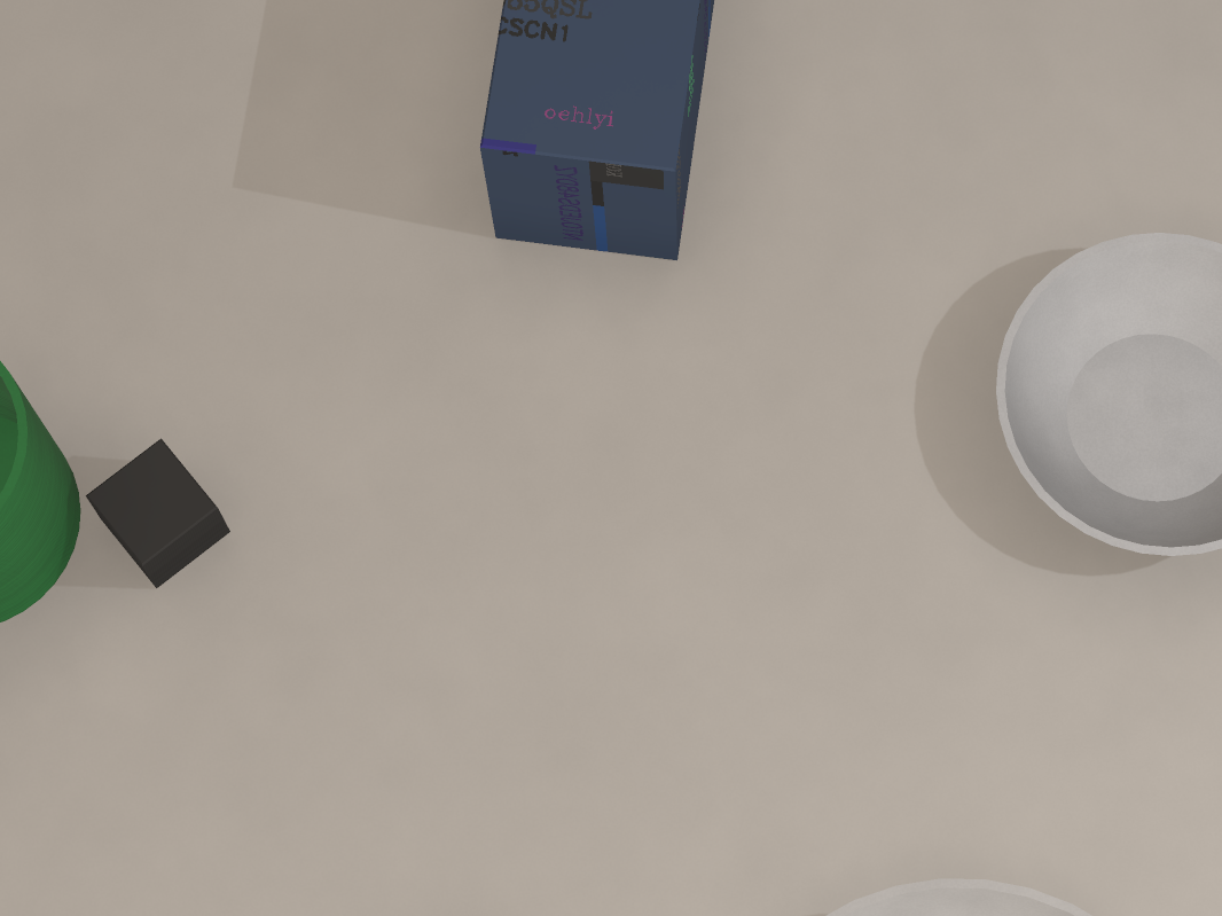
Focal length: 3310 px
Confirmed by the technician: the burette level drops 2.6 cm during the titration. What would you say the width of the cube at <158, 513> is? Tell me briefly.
Roughly 3.2 cm.

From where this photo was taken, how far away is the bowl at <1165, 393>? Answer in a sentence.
It's roughly 115.4 cm from the lens.

